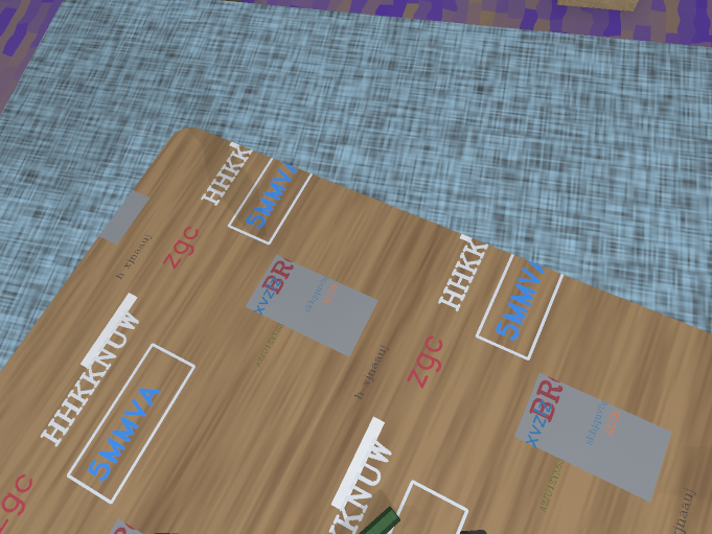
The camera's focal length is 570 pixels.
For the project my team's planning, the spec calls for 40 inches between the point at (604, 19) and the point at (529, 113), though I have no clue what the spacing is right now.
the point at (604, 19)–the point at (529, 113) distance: 51 inches
